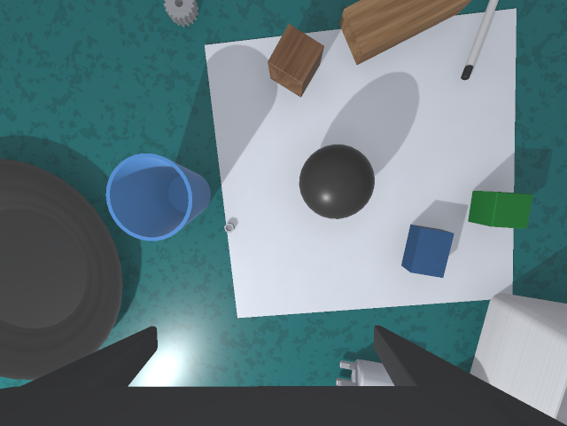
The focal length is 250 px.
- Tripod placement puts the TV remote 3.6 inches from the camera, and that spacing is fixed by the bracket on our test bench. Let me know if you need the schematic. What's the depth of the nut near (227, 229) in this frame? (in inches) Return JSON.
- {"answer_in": 10.7}
